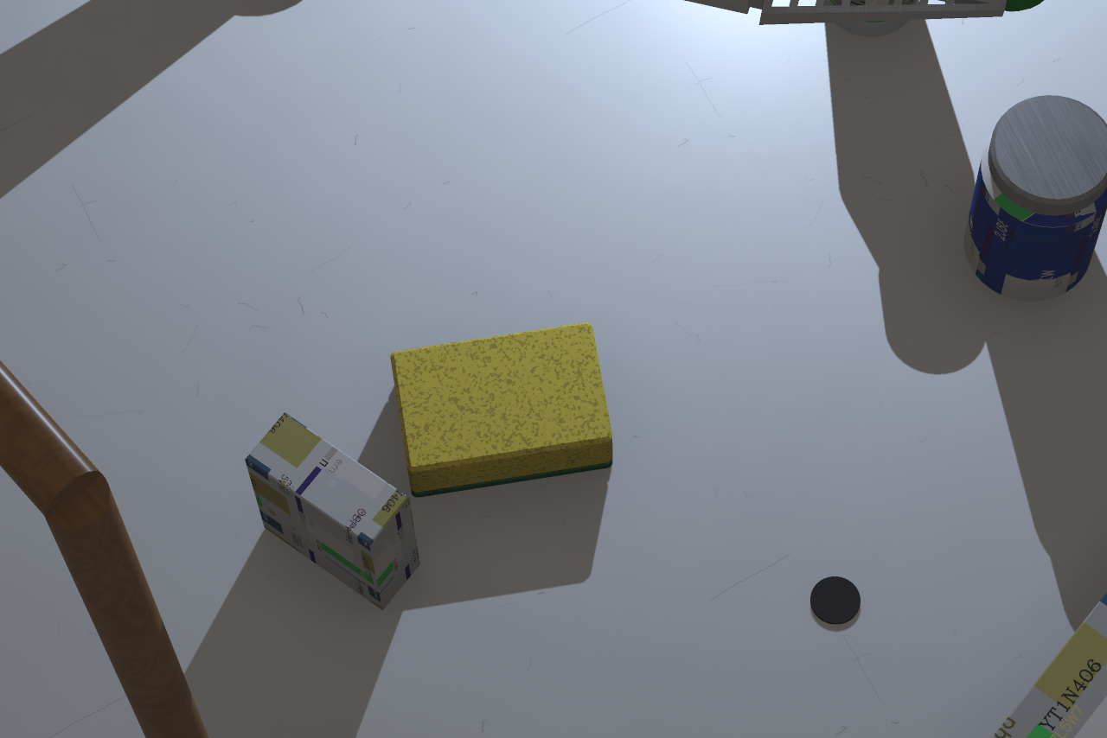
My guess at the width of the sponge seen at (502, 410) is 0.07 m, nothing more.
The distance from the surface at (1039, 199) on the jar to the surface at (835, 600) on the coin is 0.22 m.
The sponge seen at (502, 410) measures 0.1 m across.
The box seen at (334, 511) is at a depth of 1.41 m.
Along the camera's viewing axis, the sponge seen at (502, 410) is 1.49 m out.
